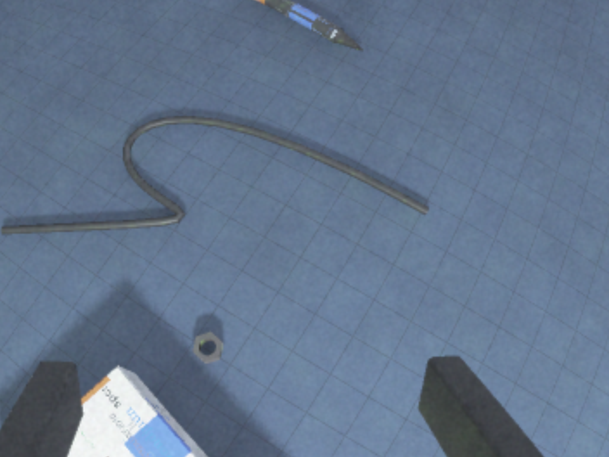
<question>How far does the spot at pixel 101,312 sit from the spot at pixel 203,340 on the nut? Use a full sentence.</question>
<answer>The Euclidean distance from the spot at pixel 203,340 on the nut to the spot at pixel 101,312 measures 57mm.</answer>
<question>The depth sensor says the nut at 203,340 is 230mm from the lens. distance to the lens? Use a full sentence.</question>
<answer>The range from the camera to the nut at 203,340 is 230mm.</answer>
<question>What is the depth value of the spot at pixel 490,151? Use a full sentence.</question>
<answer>The spot at pixel 490,151 sits 285mm from the camera.</answer>
